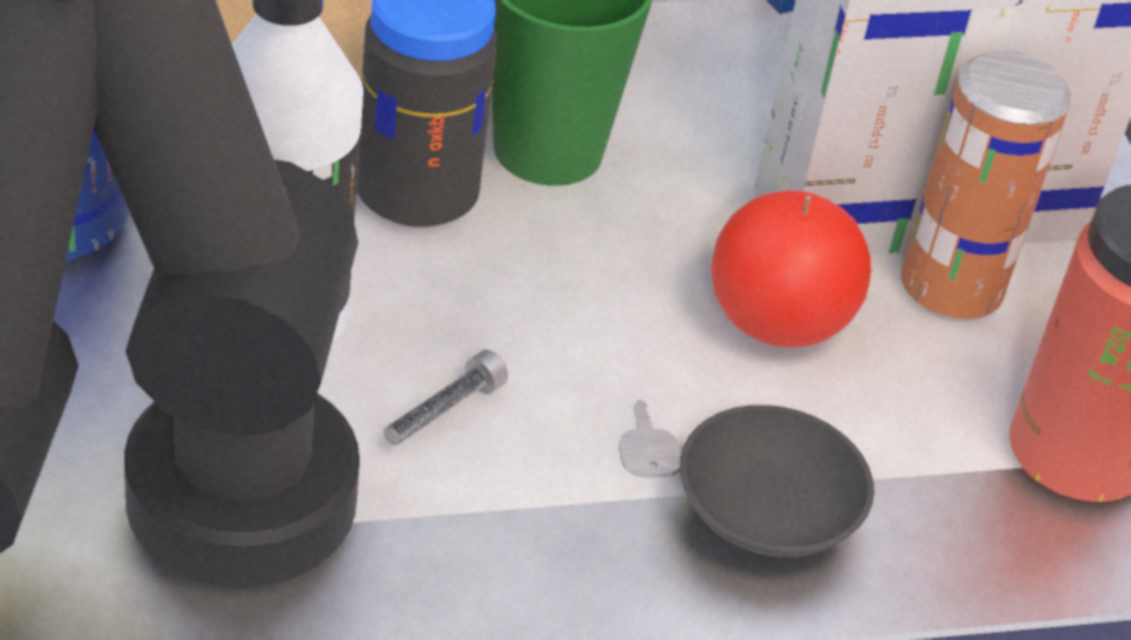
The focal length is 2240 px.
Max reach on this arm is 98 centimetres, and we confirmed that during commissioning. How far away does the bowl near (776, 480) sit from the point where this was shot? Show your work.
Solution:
Real span ≈ 8.7 cm
Edge pixels: (681, 457), (871, 504)
Apparent span = √((871 - 681)² + (504 - 457)²) = 196 px
Distance = focal length × real span / apparent span = 2240 × 8.7 / 196 = 99.4 cm
